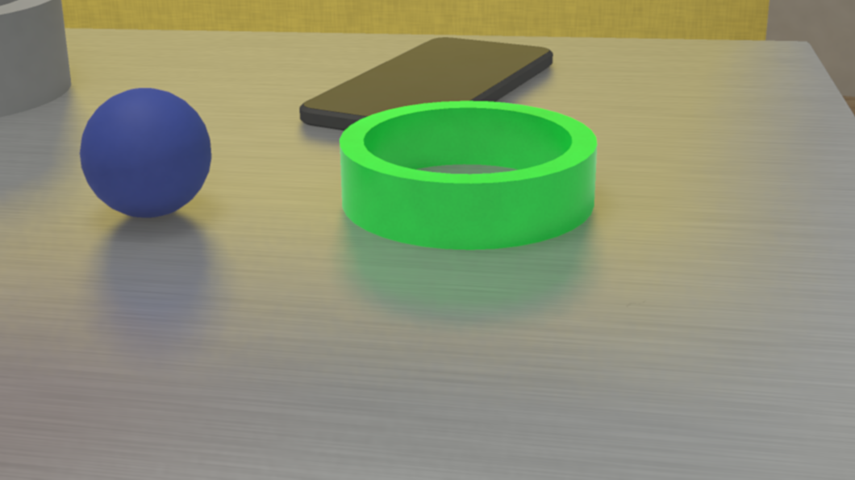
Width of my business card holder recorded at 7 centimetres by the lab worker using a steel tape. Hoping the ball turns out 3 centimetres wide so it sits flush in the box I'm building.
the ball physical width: 5 centimetres.
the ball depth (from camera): 40 centimetres.
